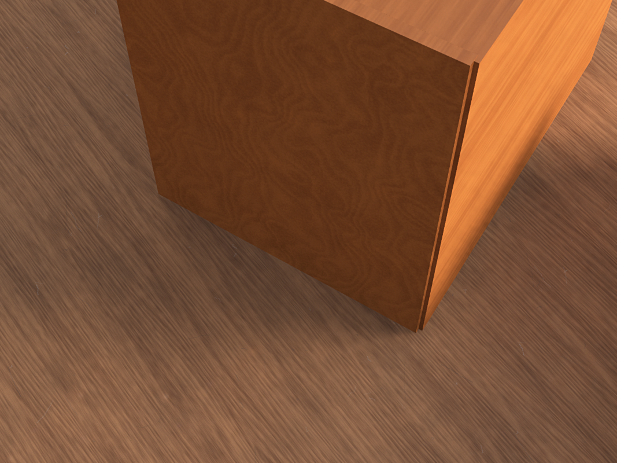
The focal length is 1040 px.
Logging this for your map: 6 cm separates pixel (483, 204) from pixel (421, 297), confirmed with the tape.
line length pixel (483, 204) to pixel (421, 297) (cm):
6
